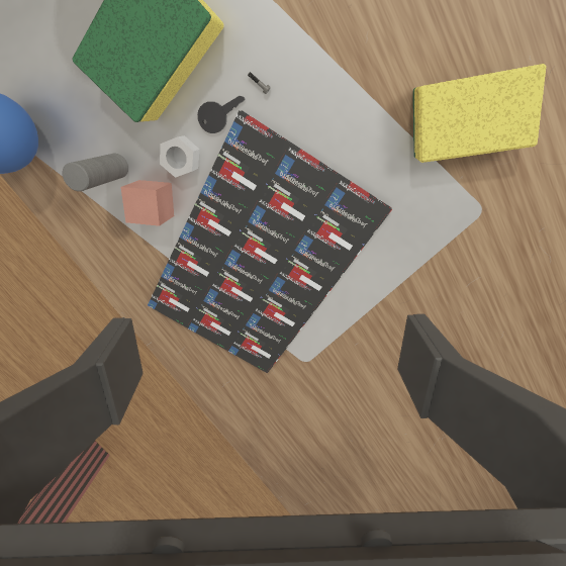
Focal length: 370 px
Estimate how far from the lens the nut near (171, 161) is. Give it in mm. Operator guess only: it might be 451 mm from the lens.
354

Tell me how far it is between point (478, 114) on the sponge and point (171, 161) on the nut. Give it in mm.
268

